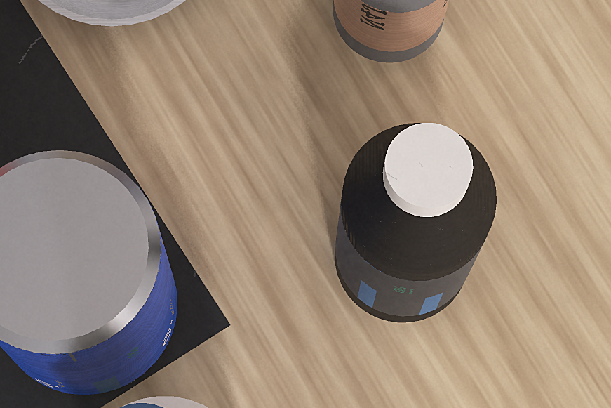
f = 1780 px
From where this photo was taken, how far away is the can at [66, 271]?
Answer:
The depth is 62.5 cm.
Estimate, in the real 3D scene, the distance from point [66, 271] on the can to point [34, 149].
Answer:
Around 13.7 cm, point to point.
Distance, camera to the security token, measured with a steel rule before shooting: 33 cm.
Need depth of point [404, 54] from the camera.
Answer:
75.3 cm from the camera.
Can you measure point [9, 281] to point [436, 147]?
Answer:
approx 15.7 cm
